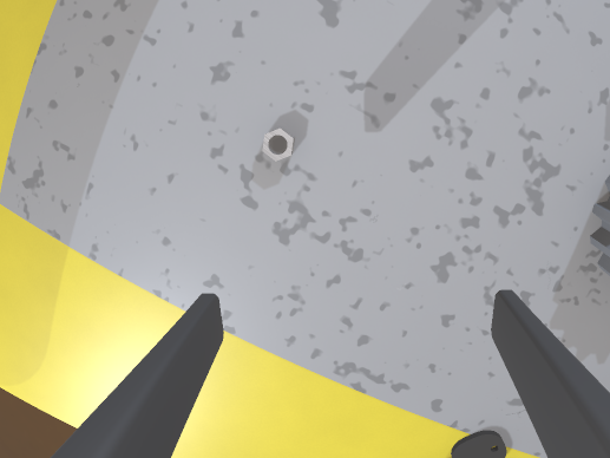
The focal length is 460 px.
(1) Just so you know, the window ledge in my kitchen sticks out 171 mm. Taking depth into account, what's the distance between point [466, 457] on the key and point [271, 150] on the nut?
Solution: 157 mm
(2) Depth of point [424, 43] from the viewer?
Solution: 138 mm
